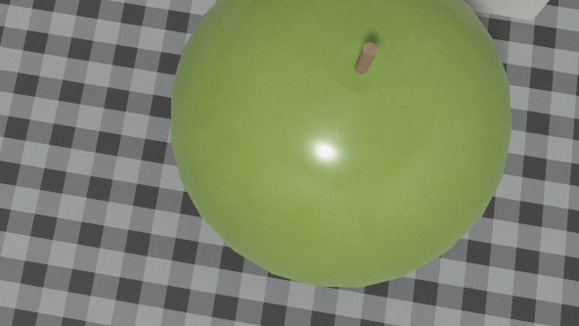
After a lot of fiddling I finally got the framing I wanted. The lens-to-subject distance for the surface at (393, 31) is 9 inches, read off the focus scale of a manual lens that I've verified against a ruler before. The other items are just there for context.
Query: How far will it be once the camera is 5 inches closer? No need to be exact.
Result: 4 inches.
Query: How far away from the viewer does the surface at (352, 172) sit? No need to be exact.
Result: Roughly 9 inches.
